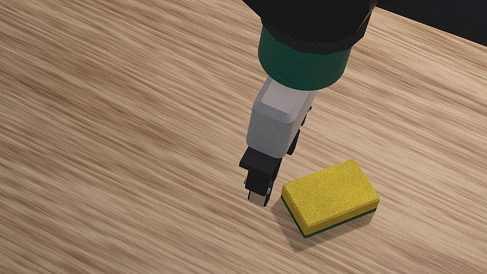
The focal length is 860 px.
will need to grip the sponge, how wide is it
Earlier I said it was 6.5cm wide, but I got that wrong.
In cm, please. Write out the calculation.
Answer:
Distance ≈ 94.3 cm
Opposite edges: (319, 171), (340, 224)
Size in the image = √((340 - 319)² + (224 - 171)²) = 57 px
Physical size = distance · size in the image / focal length = 94.3 · 57 / 860 = 6.3 cm
